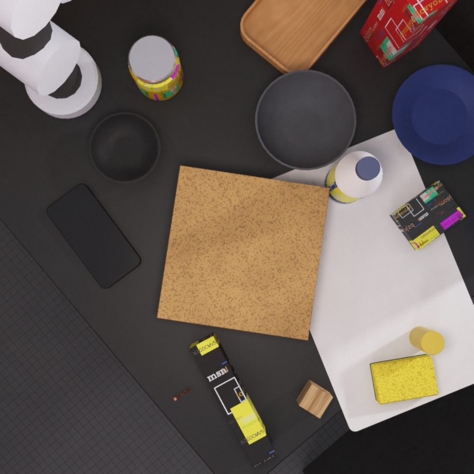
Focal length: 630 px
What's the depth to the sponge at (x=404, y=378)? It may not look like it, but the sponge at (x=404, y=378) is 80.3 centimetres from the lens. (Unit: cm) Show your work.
Depth ~ 80.3 cm, as given
No estimate is needed, so the answer is 80.3 cm.
